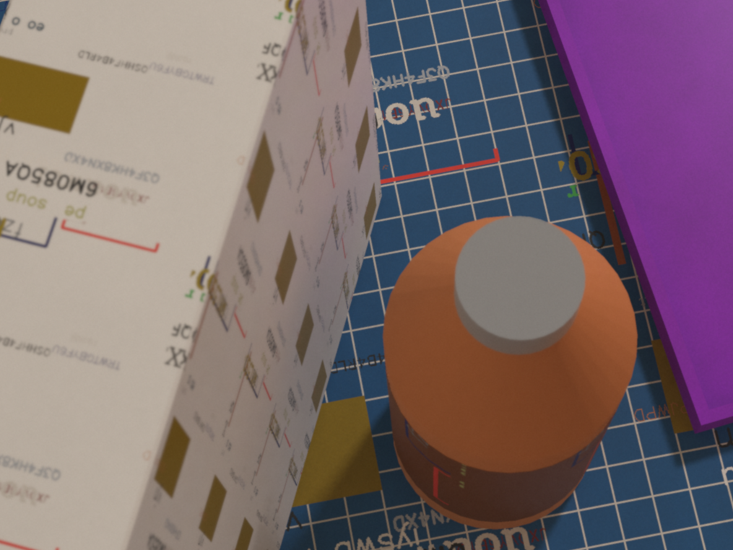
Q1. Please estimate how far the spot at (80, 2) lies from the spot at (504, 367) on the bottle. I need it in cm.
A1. 13.3

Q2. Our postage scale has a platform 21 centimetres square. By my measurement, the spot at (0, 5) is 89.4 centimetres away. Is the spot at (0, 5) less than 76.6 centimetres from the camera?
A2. no

